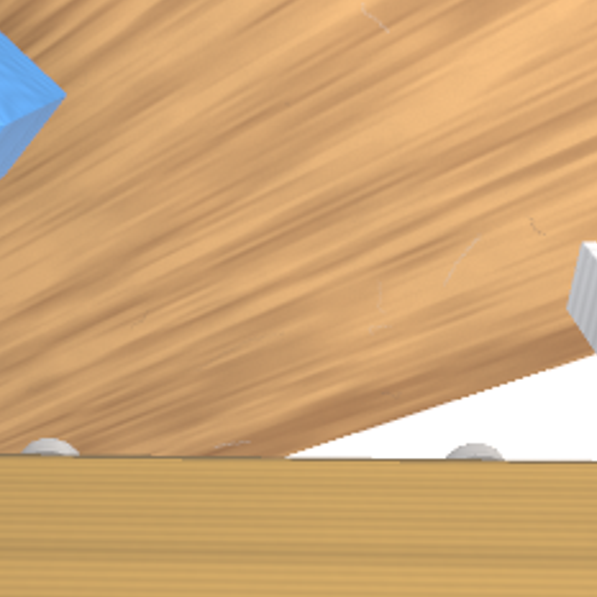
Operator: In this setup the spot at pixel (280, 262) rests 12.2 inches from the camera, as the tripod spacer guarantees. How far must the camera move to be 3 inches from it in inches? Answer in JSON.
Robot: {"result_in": 9.2}
